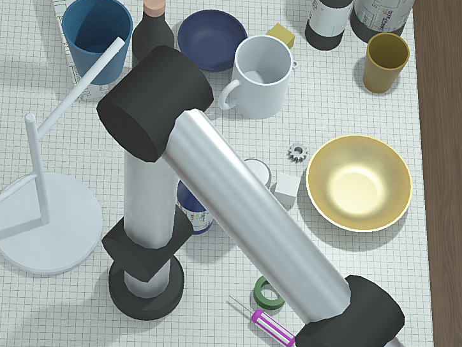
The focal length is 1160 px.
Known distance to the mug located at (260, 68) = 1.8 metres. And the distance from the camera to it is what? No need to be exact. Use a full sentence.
The distance from the camera to the mug located at (260, 68) is 1.8 metres.
